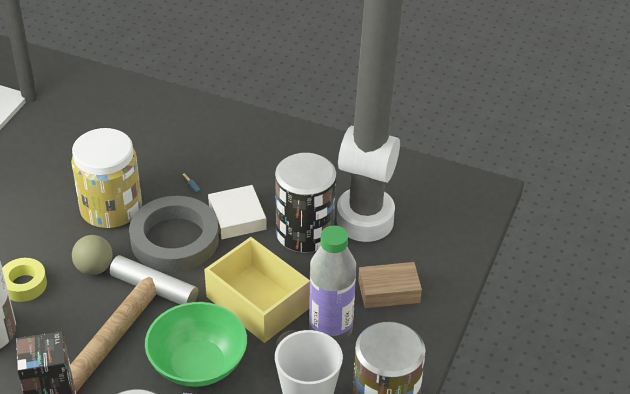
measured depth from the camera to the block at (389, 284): 4.8 feet.
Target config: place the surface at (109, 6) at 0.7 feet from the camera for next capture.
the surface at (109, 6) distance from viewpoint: 9.8 feet.
